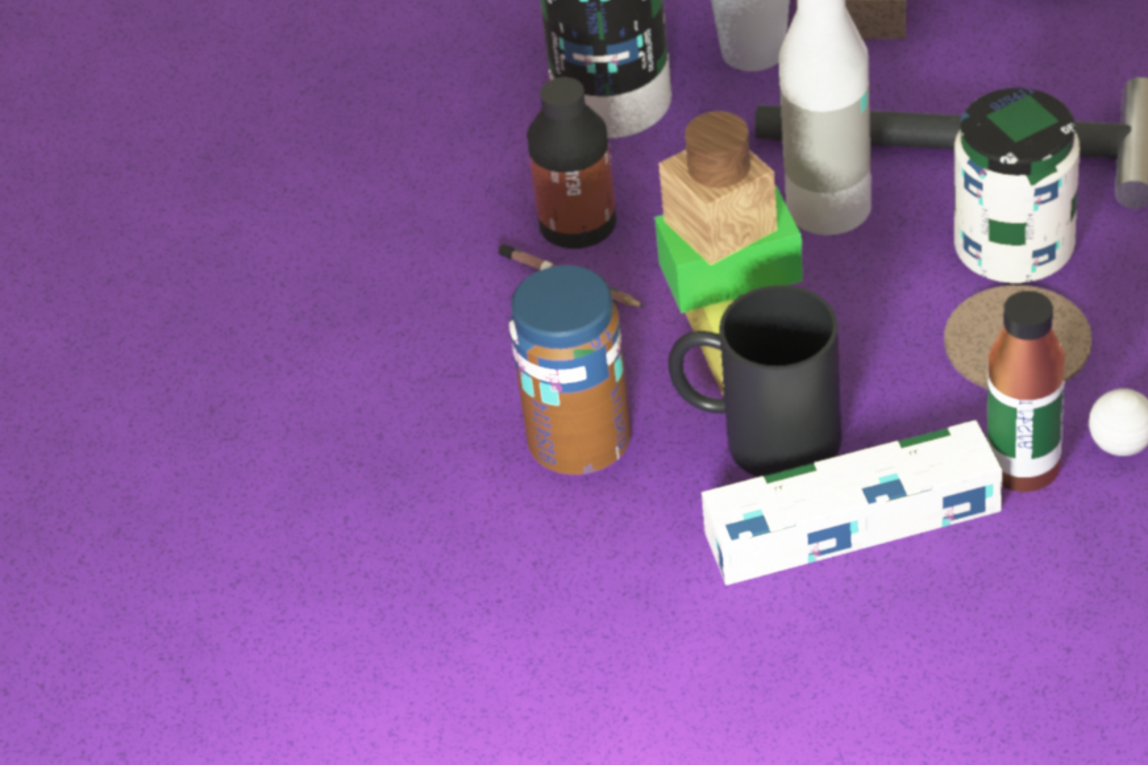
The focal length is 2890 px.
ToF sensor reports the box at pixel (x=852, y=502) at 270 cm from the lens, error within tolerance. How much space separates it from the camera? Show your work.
Distance ≈ 270.0 cm (as stated)
Answer: 270.0 cm
